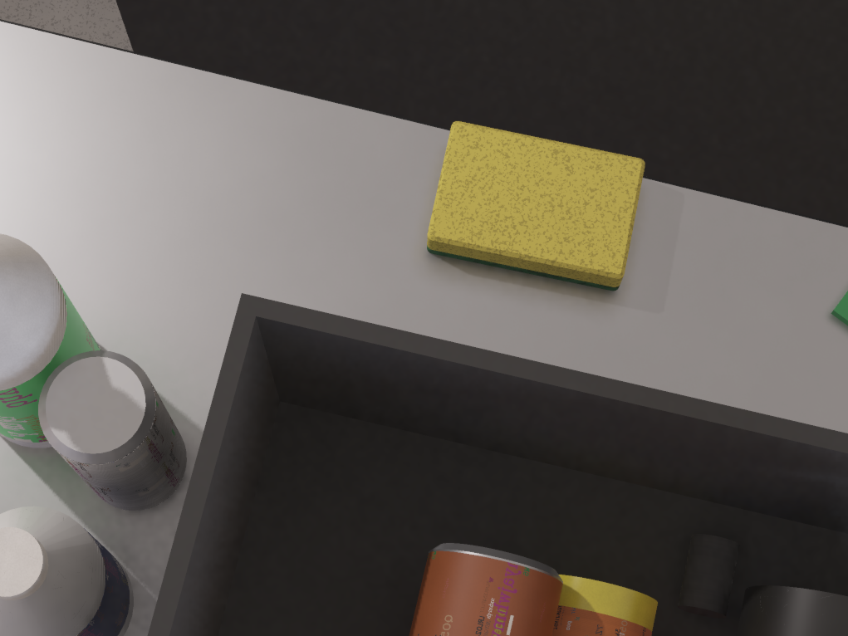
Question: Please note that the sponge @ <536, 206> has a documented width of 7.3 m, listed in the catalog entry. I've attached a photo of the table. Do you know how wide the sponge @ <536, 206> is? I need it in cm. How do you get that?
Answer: 7.3 m can't be right, so I'll go by the picture.
Distance from the camera: about 98.0 cm
Endpoints: (522, 271), (549, 139)
Apparent span = sqrt((549 - 522)^2 + (271 - 139)^2) = 135 px
Focal length: about 1830 px
Physical span = distance from the camera * apparent span / focal length = 98.0 * 135 / 1830 = 7.2 cm
